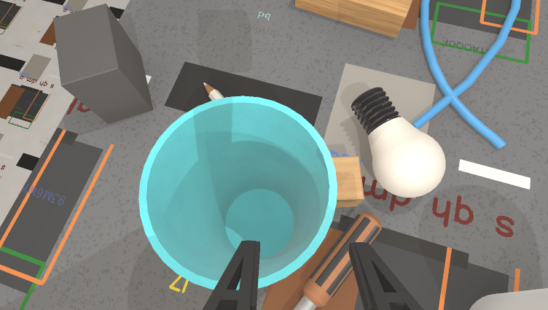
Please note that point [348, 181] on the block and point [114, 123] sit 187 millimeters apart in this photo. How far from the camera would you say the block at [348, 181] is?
211 millimeters
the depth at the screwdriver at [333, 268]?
205 millimeters
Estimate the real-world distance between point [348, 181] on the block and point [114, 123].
187 millimeters
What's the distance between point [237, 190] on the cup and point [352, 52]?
151 millimeters
